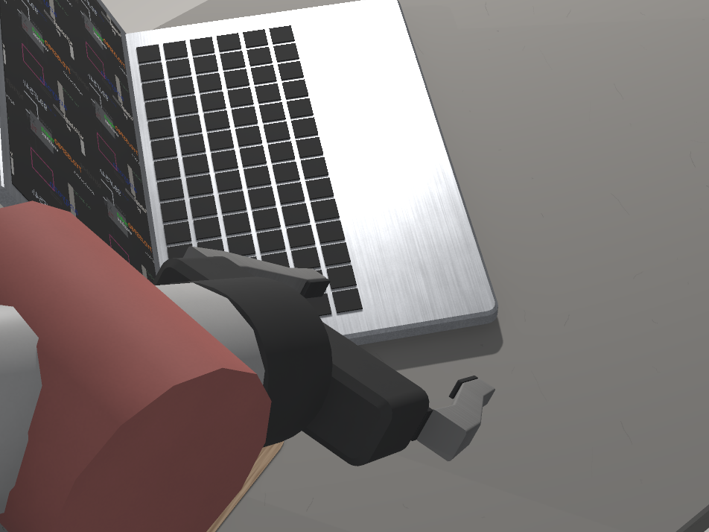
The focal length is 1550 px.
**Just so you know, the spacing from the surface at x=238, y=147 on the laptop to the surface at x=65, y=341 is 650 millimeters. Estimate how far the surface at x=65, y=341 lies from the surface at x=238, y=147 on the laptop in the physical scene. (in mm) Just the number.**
650

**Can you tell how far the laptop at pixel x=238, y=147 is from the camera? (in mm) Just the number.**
1134

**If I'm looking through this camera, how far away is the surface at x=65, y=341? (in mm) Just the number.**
493

